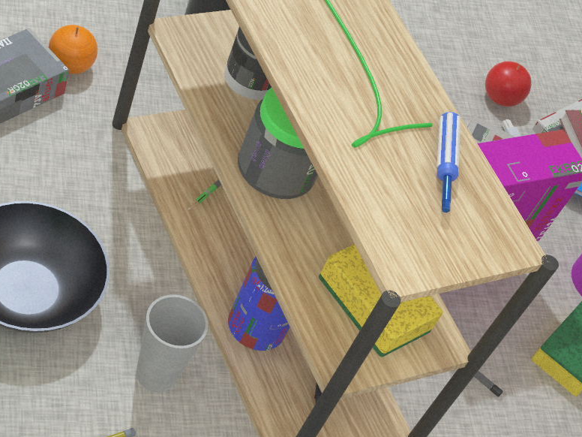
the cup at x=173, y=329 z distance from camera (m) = 1.41
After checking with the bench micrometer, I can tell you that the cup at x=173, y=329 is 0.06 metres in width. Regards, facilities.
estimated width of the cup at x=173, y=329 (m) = 0.06
